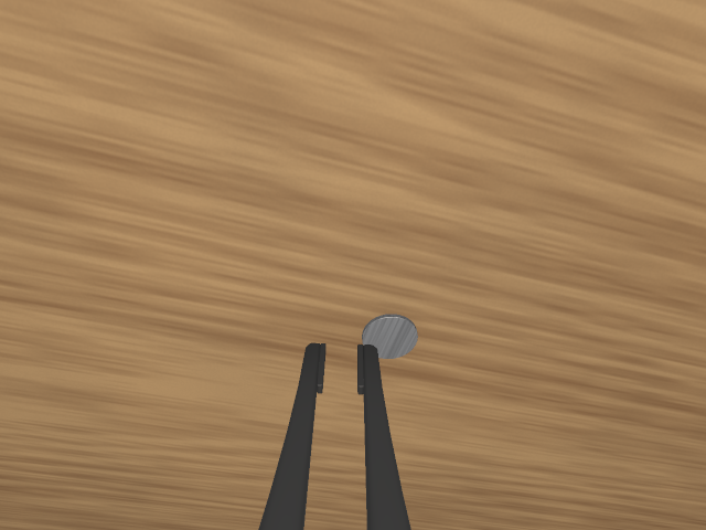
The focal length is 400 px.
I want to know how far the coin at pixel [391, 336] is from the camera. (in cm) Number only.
14.7
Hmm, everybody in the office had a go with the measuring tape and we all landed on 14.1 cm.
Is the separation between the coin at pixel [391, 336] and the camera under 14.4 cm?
yep
